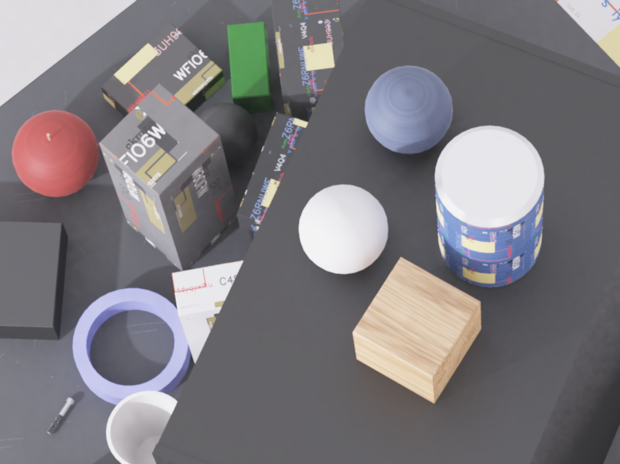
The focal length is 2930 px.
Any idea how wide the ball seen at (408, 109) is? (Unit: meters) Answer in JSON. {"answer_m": 0.06}
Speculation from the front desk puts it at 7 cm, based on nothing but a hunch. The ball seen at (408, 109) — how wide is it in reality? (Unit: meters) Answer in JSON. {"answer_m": 0.06}
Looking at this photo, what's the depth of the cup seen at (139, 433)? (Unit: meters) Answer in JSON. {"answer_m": 2.47}
